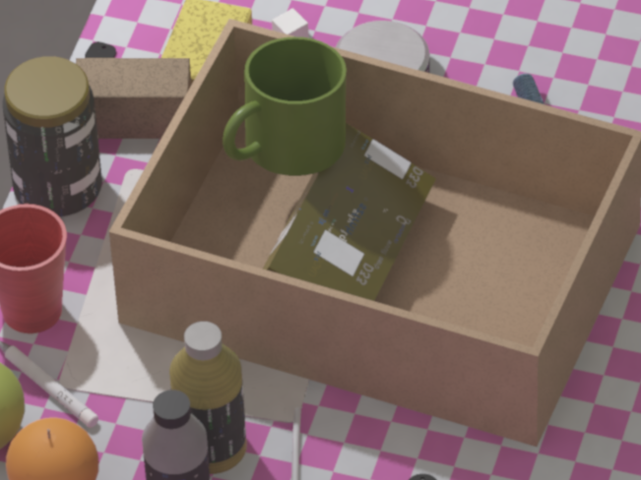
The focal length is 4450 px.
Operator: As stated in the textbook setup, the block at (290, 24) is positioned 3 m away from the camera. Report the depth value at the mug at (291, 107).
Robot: around 2.81 m
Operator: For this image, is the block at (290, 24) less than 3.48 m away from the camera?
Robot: yes
